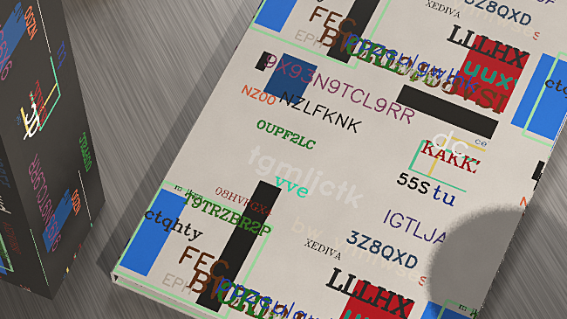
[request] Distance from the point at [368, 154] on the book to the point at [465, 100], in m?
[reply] About 0.058 meters.
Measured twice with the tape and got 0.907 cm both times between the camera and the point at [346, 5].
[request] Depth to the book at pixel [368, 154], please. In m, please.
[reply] 0.866 meters from the camera.
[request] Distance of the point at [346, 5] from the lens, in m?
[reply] It looks closer to 0.907 meters, so I'd double-check that 0.907 cm.
